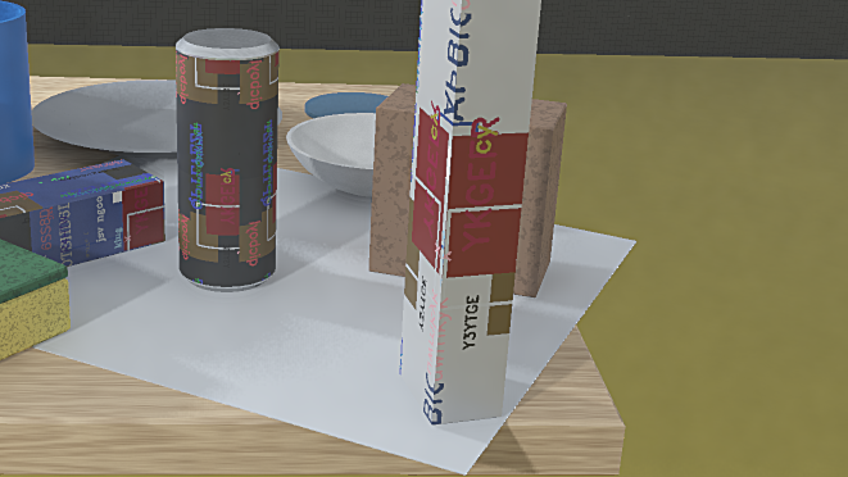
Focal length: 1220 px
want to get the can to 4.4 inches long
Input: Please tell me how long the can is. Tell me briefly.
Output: close to 5.5 inches
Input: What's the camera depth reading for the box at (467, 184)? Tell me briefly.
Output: Close to 19.6 inches.
